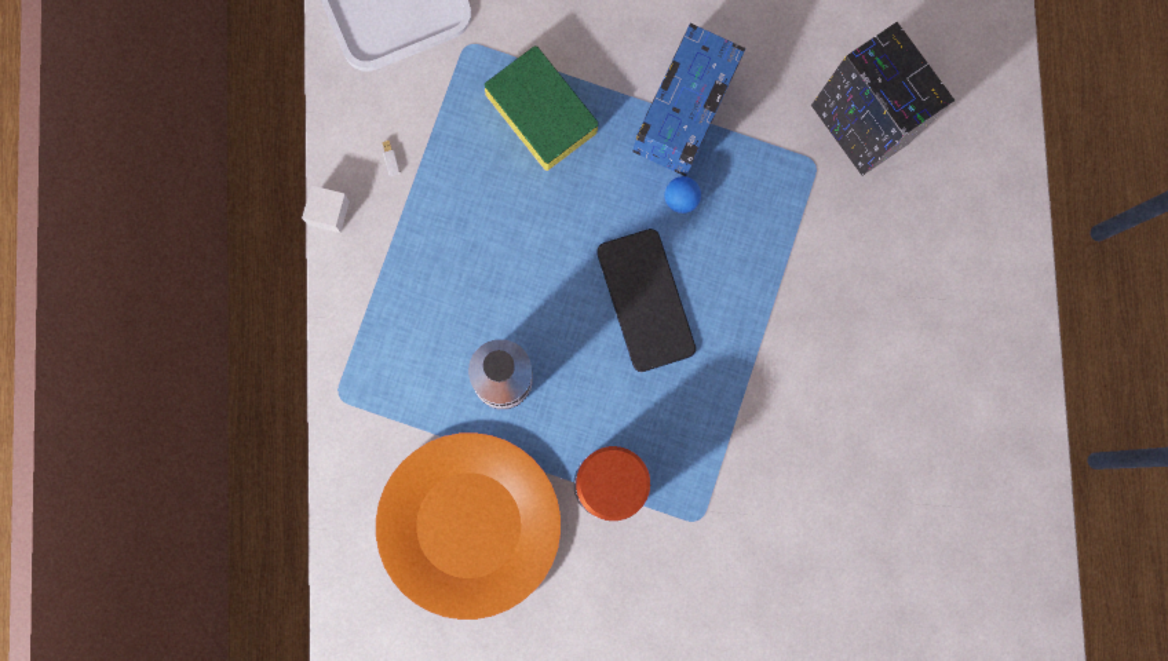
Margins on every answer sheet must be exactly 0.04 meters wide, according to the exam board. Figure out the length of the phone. 0.15 meters
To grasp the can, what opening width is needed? 0.08 meters
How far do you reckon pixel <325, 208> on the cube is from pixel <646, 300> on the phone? 0.36 meters
